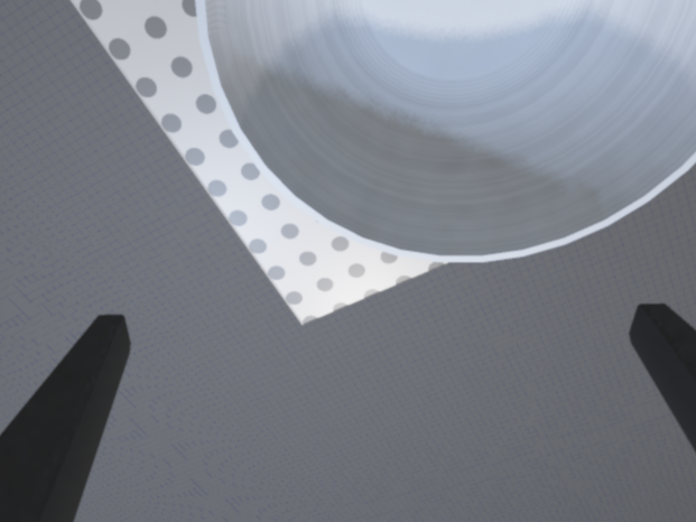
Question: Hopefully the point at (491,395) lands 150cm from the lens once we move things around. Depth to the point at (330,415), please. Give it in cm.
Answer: The point at (330,415) has a depth from the camera of 131.2cm.

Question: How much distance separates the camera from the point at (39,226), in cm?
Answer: The point at (39,226) sits 104.5cm from the camera.

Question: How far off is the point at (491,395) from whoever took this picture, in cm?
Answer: The distance from the camera to the point at (491,395) is 129.9cm.

